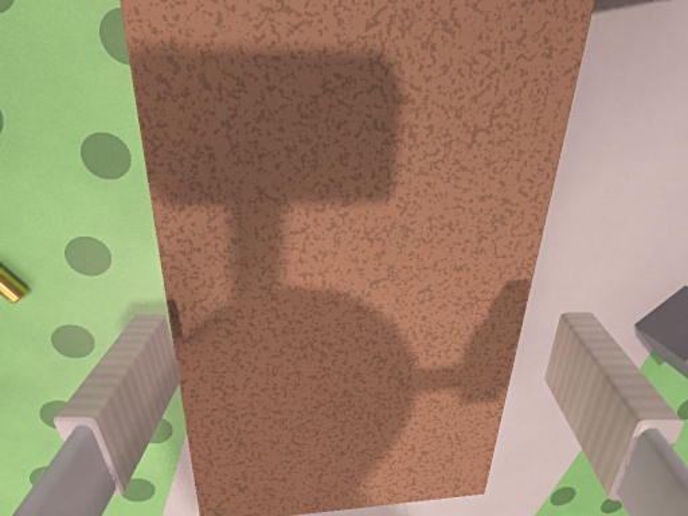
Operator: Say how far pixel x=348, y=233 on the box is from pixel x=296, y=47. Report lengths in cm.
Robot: 5 centimetres
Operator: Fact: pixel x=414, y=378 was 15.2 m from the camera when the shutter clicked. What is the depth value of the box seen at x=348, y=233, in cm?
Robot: 12.6 centimetres
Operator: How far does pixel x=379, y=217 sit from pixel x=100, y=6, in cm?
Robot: 10.8 centimetres
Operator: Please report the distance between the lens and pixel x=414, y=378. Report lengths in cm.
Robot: That 15.2 m doesn't fit this picture. I'd estimate 15.2 centimetres.
